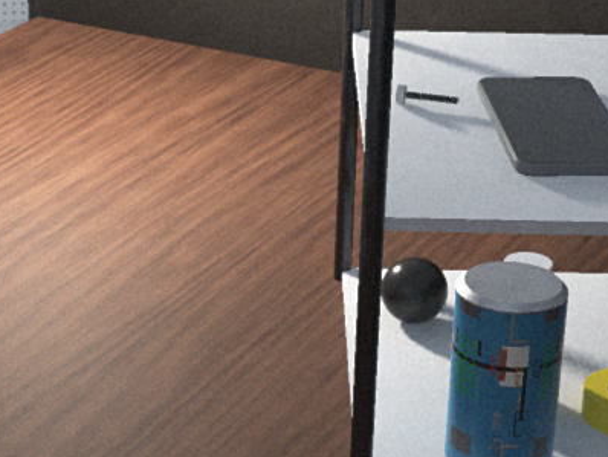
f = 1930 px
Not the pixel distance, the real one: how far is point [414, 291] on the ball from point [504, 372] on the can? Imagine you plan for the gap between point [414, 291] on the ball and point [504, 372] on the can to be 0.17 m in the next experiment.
0.212 m
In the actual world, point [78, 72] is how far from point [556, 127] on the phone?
0.779 m
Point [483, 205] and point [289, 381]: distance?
0.264 m
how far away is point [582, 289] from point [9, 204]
0.467 m
